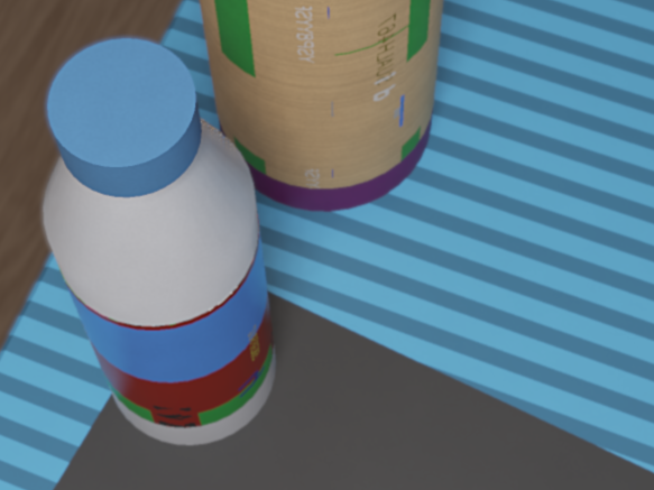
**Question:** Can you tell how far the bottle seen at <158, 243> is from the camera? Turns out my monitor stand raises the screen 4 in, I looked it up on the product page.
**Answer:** Roughly 12.7 in.

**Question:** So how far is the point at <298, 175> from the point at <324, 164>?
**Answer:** The distance is about 0.4 in.

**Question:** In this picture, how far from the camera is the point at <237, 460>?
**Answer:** Roughly 16.7 in from the viewpoint.

